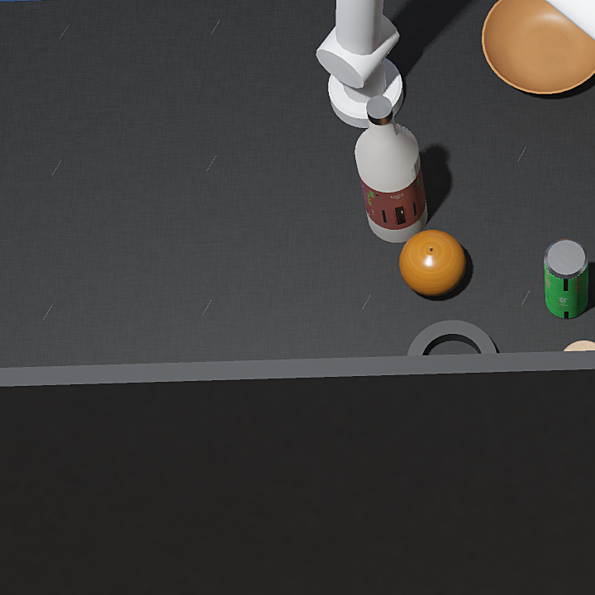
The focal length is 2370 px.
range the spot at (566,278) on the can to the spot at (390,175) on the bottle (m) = 0.24
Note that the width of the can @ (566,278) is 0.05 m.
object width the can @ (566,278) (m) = 0.05
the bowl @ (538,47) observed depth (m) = 2.99
